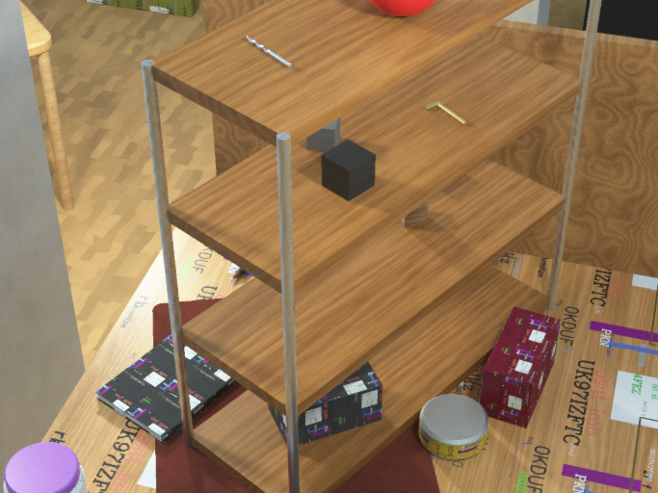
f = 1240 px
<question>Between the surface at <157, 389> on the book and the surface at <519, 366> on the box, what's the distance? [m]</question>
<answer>0.46 m</answer>
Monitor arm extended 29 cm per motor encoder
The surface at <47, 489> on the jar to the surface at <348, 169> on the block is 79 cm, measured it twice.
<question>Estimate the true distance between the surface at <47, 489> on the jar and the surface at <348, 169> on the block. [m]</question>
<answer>0.79 m</answer>
